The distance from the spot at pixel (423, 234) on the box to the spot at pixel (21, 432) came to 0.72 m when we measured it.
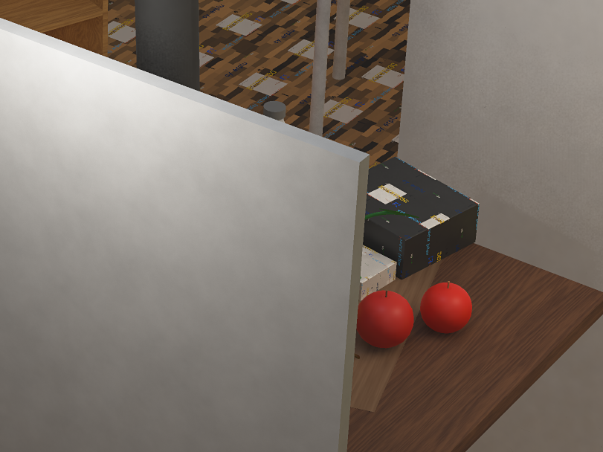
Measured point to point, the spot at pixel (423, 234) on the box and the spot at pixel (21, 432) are 0.72 m apart.
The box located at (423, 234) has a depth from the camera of 3.7 m.
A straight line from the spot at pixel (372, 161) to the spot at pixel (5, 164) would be 2.67 m long.
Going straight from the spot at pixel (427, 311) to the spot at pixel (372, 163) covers 2.17 m.
